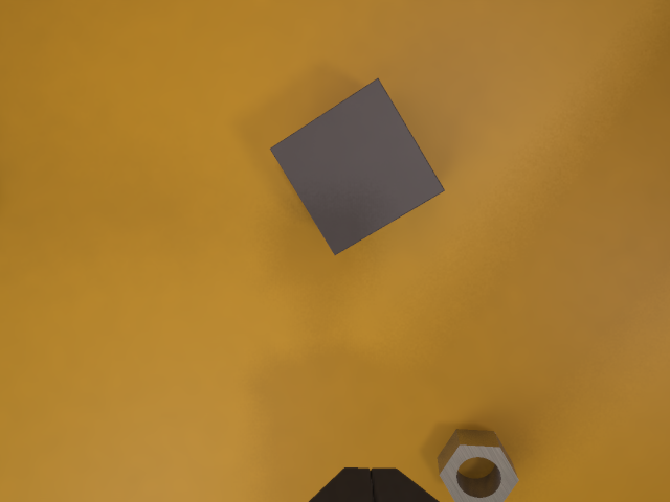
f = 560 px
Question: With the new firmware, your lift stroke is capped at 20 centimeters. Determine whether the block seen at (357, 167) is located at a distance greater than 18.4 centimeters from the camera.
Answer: yes

